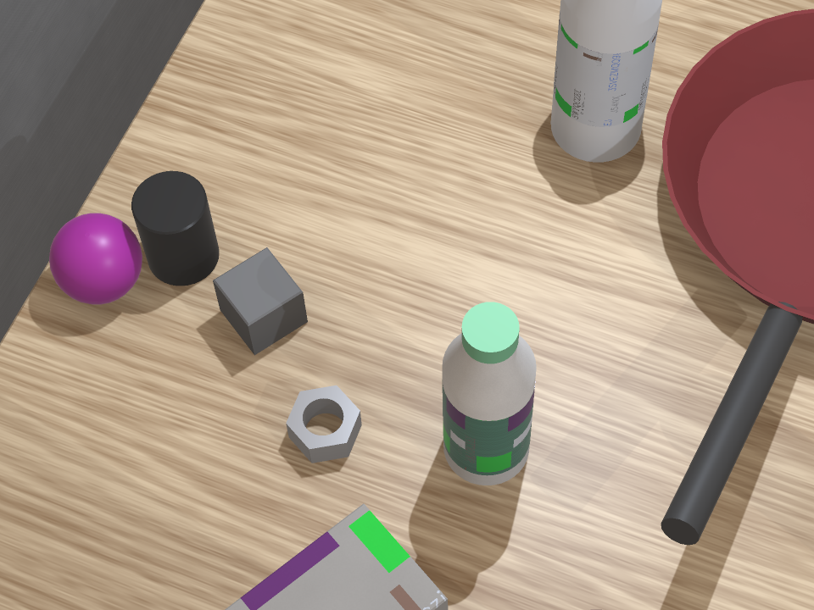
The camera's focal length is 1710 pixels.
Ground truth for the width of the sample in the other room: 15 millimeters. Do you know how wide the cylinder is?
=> I'd say 45 millimeters.
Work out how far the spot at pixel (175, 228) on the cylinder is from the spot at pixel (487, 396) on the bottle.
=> About 234 millimeters.
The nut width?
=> 43 millimeters wide.
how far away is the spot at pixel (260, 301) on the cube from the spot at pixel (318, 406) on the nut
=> I'd say 72 millimeters.
